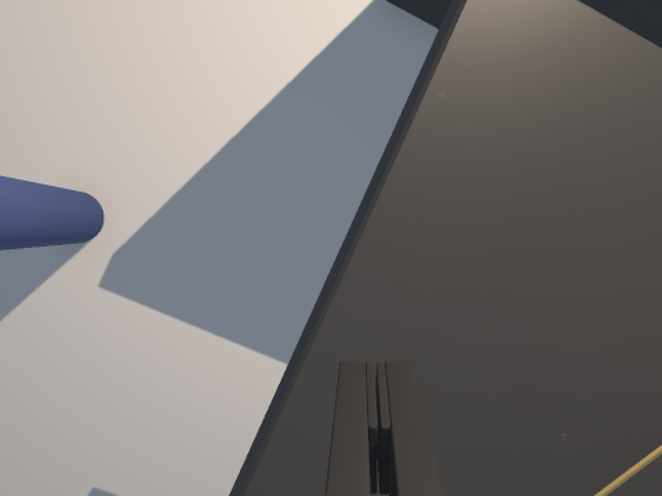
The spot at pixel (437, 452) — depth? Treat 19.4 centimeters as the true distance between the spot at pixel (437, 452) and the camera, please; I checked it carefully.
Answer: 19.4 centimeters
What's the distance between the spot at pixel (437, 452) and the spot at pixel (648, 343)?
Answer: about 9.4 centimeters
